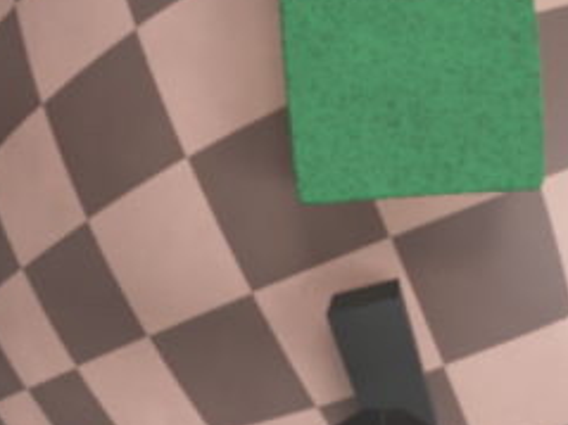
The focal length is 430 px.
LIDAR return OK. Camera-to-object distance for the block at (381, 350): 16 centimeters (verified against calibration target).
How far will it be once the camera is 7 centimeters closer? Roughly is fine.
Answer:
That comes to 9 centimeters.
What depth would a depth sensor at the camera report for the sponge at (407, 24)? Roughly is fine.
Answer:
Along the camera's viewing axis, the sponge at (407, 24) is 12 centimeters out.
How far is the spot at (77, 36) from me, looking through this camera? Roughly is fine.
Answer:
Relative to the camera, the spot at (77, 36) sits at a depth of 19 centimeters.
